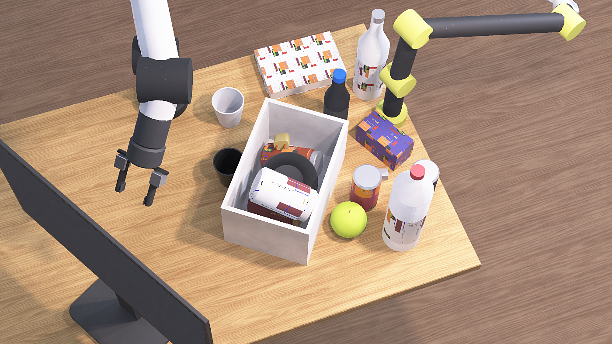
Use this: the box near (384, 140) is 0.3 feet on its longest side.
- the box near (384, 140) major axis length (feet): 0.3
